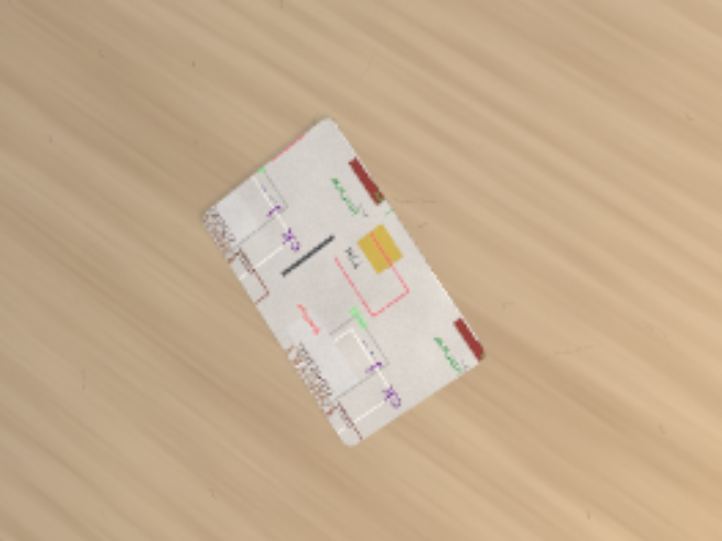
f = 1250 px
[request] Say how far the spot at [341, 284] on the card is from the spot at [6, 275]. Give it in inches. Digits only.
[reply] 4.8
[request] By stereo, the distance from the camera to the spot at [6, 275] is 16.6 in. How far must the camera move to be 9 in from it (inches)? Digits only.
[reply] 7.6
